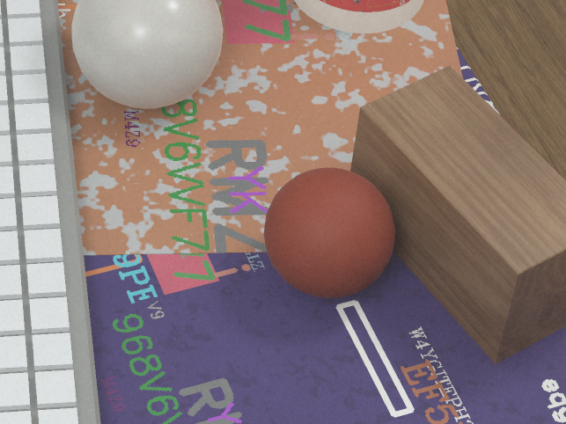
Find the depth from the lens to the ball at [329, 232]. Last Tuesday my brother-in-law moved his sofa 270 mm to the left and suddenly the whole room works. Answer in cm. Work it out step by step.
True span: about 5.6 cm
Edge pixels: (264, 232), (394, 232)
Span in pixels = 394 - 264 = 130 px
Focal length: about 2070 px
Depth = focal length * true span / span in pixels = 2070 * 5.6 / 130 = 89.2 cm
